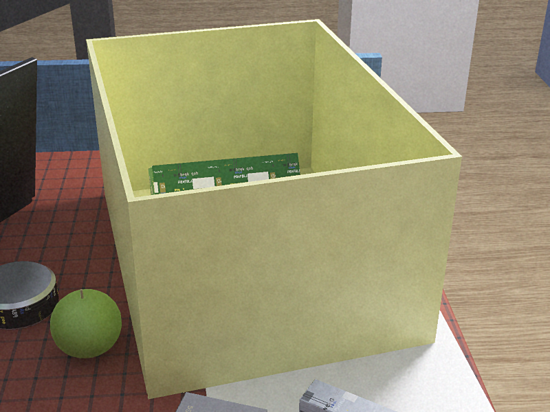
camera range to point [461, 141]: 297 centimetres
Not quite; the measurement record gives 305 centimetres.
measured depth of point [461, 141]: 305 centimetres
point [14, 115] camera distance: 99 centimetres
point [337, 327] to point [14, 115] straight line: 48 centimetres
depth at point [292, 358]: 81 centimetres
